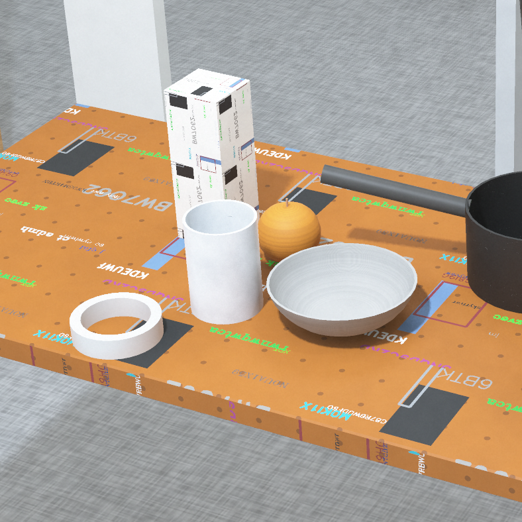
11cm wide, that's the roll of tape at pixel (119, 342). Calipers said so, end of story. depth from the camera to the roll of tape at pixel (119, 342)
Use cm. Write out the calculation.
True span = 11.0 cm (from the question)
Opposite edges: (71, 330), (162, 321)
Apparent span = √((162 - 71)² + (330 - 321)²) = 91 px
Focal length ≈ 1730 px
Distance = focal length · true span / apparent span = 1730 · 11.0 / 91 = 209.1 cm
